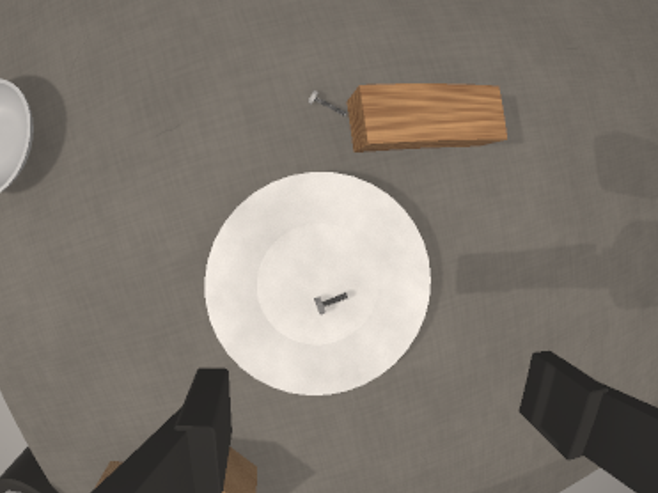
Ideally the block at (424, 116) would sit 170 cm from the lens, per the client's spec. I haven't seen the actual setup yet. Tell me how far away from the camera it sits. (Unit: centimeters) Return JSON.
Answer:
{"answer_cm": 22.9}
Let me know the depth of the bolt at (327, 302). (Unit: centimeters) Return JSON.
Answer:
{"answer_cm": 26.2}
